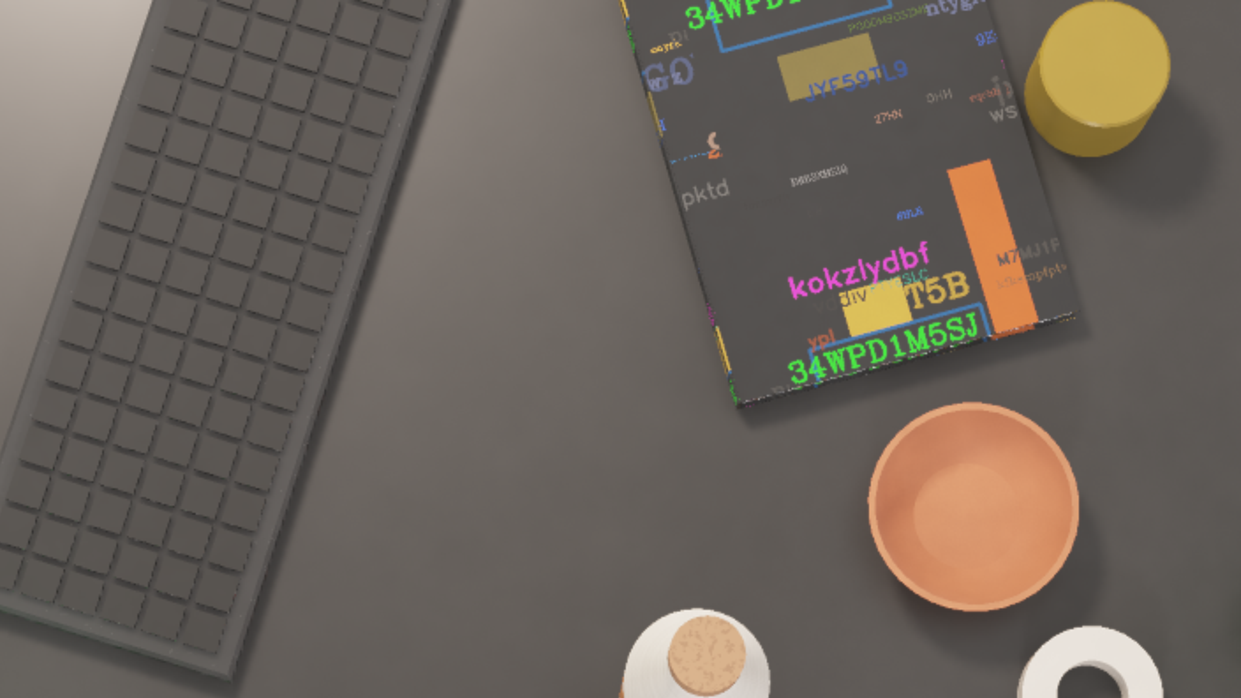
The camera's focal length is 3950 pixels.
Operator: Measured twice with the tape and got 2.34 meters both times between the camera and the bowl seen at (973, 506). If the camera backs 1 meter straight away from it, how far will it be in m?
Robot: 3.34
